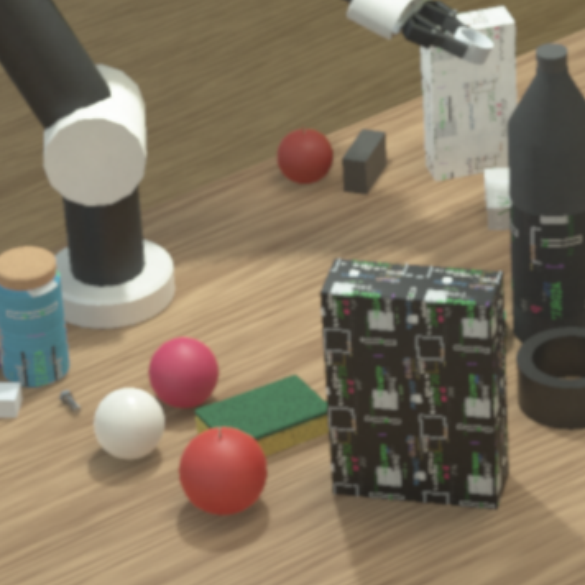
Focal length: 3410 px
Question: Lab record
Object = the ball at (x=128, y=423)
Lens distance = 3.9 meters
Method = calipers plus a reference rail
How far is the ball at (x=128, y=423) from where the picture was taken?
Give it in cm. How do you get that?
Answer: Depth ≈ 390.0 cm (given)
There's nothing to calculate: the depth is 390.0 cm.
